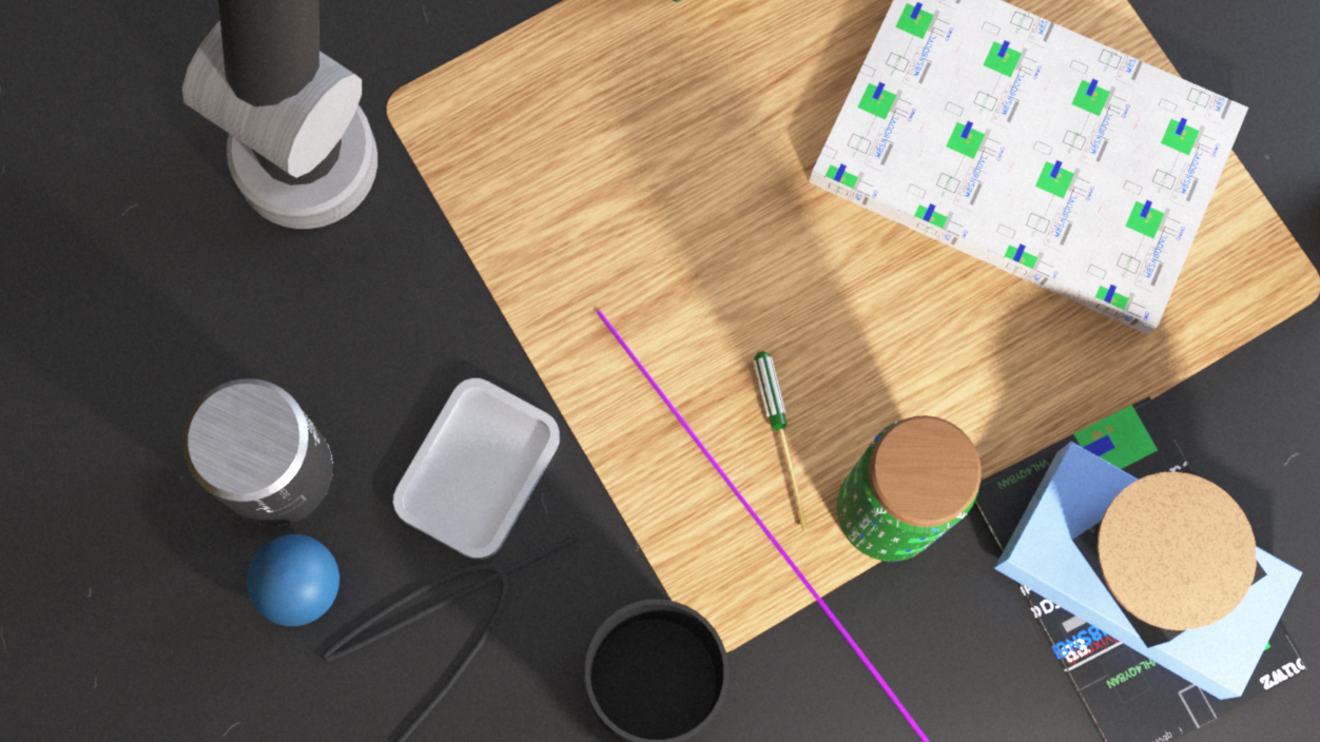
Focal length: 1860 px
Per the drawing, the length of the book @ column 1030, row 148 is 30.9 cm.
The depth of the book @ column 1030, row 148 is 155.7 cm.
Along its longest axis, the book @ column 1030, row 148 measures 30.9 cm.
